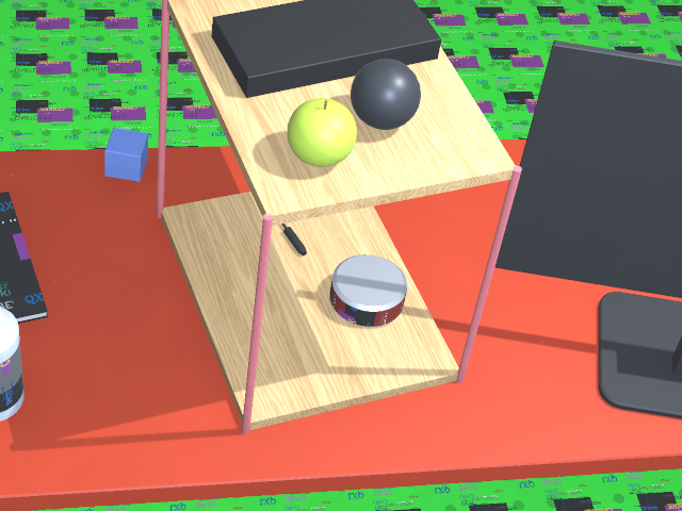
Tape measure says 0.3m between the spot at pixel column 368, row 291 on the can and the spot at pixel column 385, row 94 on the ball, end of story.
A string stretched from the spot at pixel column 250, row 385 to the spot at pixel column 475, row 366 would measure 0.26m.
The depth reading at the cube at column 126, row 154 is 1.56m.
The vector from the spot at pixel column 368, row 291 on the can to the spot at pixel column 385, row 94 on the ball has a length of 0.3m.
